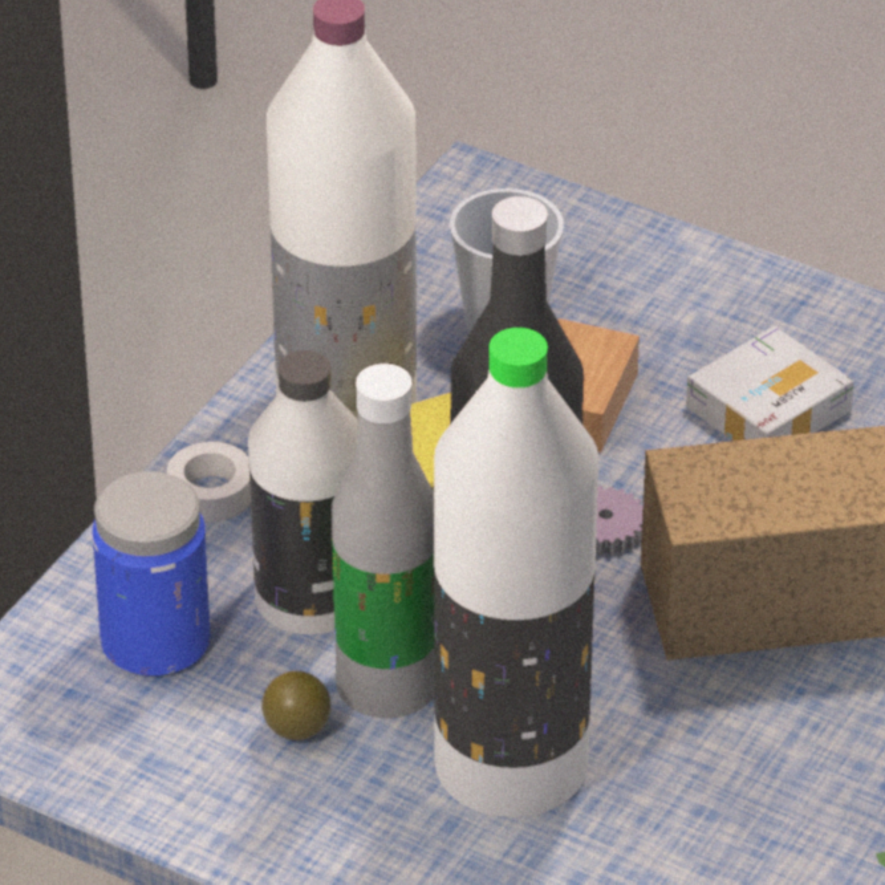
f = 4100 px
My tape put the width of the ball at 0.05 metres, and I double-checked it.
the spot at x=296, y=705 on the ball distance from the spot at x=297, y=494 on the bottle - 0.15 metres.
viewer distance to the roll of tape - 3.21 metres.
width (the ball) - 0.05 metres.
